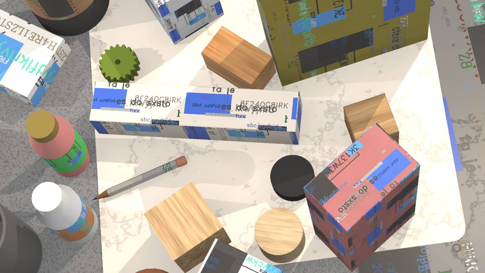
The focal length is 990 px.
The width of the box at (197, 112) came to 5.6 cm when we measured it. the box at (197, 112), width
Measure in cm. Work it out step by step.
Actual span = 5.6 cm (given)
Answer: 5.6 cm
